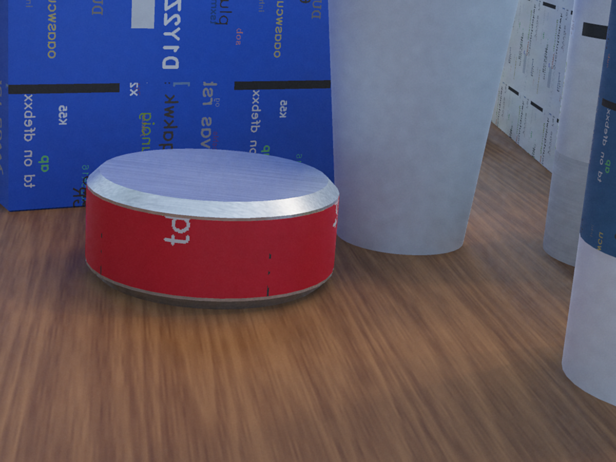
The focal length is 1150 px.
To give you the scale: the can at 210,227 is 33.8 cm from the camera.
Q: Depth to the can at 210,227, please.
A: 33.8 cm
